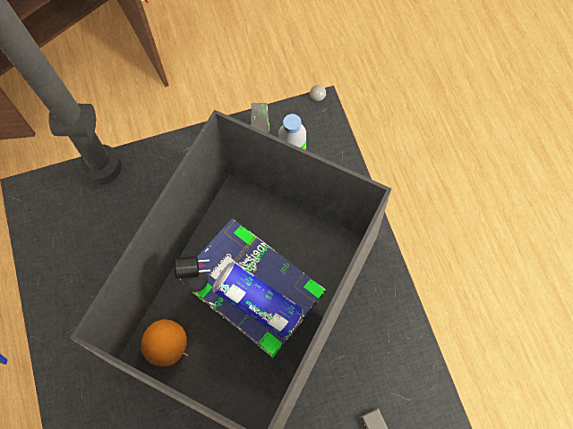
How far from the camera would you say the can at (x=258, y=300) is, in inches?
38.2 inches
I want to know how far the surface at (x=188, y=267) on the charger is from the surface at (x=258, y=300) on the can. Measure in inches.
4.7 inches
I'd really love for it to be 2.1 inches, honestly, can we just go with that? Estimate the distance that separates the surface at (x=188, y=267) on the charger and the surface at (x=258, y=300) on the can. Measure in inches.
4.7 inches
